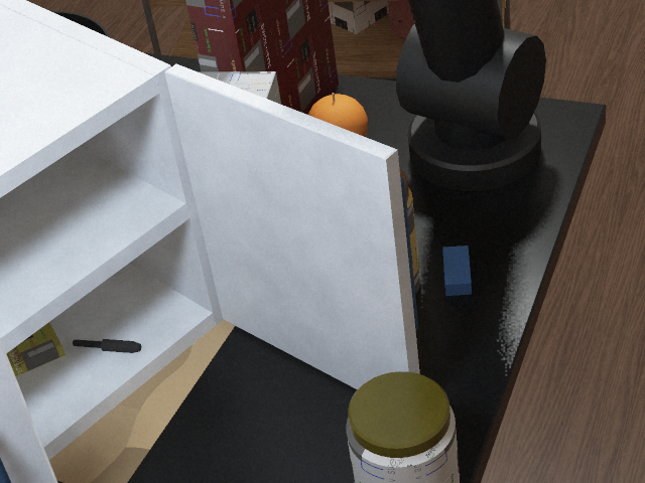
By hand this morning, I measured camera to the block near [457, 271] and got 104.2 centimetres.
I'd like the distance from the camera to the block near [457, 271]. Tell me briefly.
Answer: I'll go with the given 104.2 centimetres.
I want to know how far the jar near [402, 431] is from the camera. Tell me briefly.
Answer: 83 centimetres.
